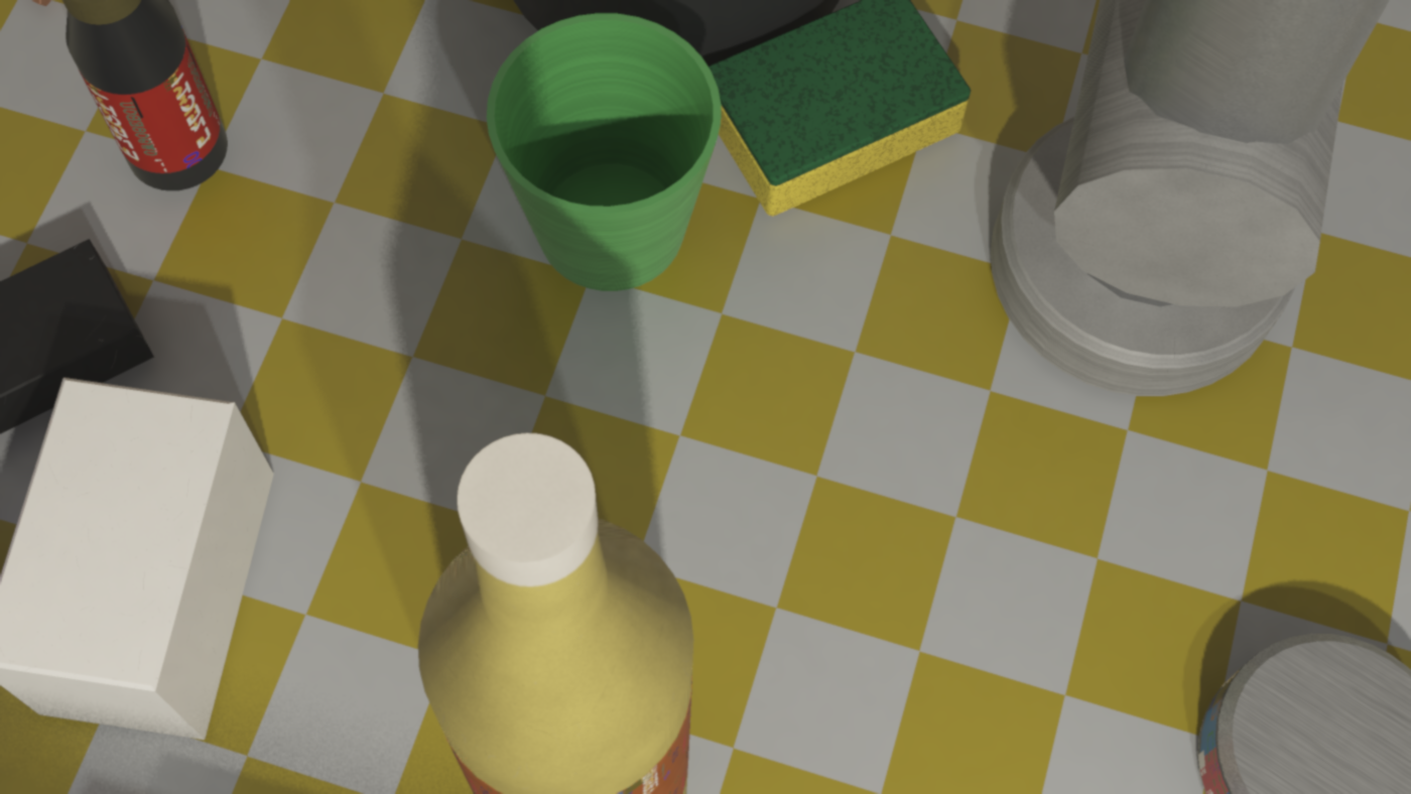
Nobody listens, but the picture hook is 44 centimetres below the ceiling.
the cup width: 9 centimetres.
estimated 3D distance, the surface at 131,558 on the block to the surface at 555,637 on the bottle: 24 centimetres.
